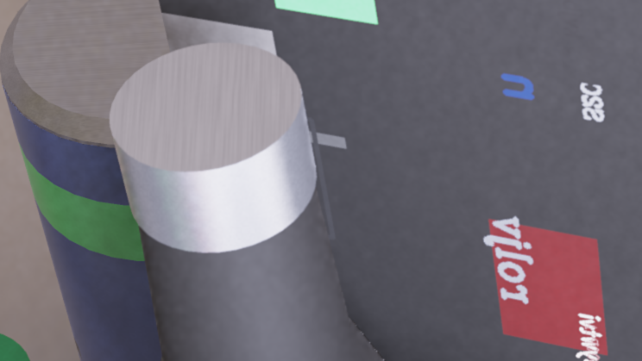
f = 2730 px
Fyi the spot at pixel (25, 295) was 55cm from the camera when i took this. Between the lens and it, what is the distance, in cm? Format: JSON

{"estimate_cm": 55}

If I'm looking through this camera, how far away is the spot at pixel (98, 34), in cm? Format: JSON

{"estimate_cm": 48}

